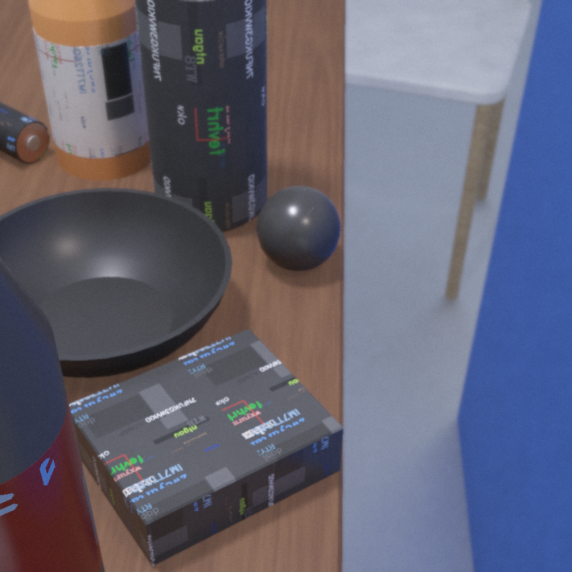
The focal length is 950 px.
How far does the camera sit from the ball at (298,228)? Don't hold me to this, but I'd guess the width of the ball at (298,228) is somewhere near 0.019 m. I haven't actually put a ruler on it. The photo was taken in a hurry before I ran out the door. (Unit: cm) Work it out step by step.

Physical span: about 4.1 cm
Opposite edges: (257, 228), (339, 228)
Apparent span = 339 - 257 = 82 px
Distance = focal length * physical span / apparent span = 950 * 4.1 / 82 = 47.5 cm
